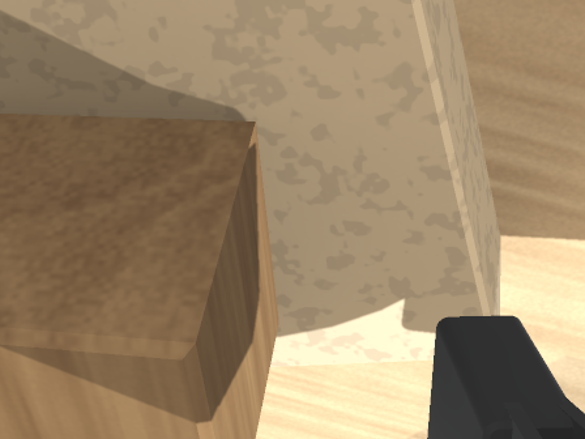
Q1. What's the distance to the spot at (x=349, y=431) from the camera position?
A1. 20.7 cm

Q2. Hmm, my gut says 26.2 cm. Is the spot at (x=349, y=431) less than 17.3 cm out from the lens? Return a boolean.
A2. False

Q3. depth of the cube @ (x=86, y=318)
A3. 10.1 cm

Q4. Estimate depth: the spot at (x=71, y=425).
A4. 10.9 cm

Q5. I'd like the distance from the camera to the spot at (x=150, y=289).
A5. 10.3 cm

